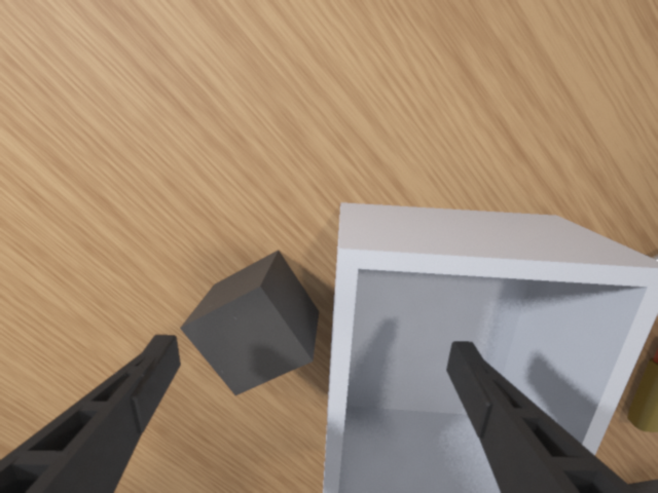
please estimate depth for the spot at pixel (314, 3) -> roughly 137 millimeters
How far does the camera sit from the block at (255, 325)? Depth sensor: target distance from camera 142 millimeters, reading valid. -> 142 millimeters
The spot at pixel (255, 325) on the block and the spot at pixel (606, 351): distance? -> roughly 129 millimeters
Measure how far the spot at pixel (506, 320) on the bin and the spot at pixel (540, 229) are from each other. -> roughly 62 millimeters
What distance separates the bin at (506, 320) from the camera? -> roughly 179 millimeters
